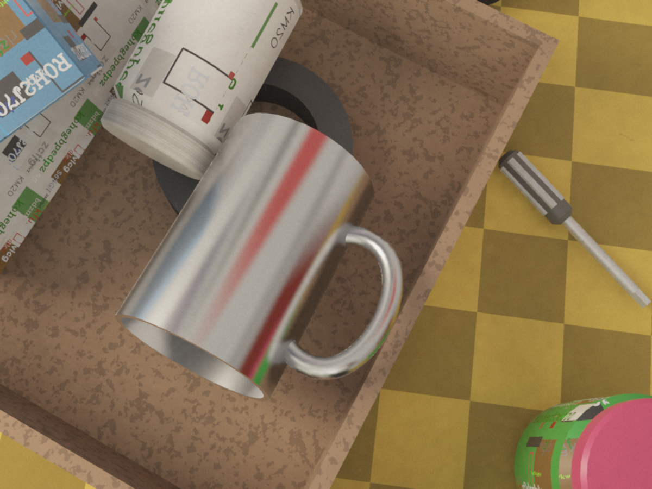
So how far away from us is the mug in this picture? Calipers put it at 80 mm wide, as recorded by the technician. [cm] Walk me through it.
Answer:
True size = 8.0 cm (as stated)
Opposite edges: (183, 207), (387, 335)
Apparent size = √((387 − 183)² + (335 − 207)²) = 241 px
Focal length ≈ 730 px
Depth = focal length × true size / apparent size = 730 × 8.0 / 241 = 24.2 cm
